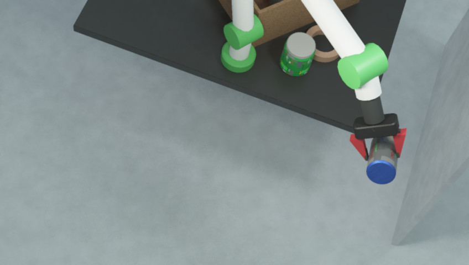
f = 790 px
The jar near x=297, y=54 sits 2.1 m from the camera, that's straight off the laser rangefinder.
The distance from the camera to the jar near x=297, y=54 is 2.1 m.
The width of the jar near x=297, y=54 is 0.08 m.
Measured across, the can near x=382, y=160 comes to 0.06 m.
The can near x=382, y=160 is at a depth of 1.72 m.
